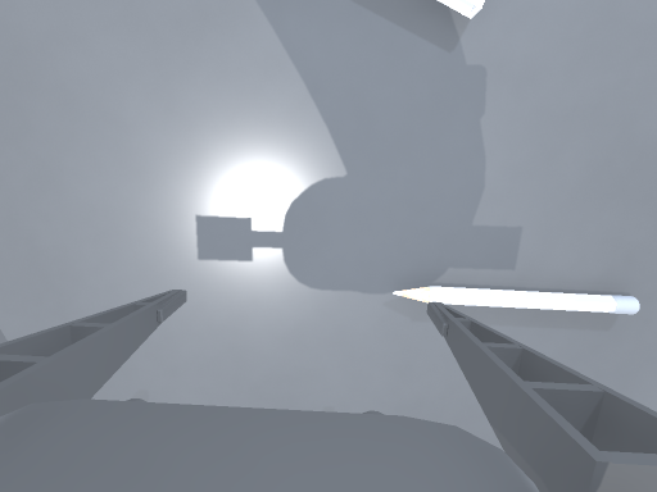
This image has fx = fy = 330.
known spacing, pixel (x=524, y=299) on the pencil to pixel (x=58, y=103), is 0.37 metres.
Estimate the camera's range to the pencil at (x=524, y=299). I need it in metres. 0.25
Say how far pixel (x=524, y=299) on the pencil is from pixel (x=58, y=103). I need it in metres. 0.37
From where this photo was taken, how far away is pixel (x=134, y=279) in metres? 0.26
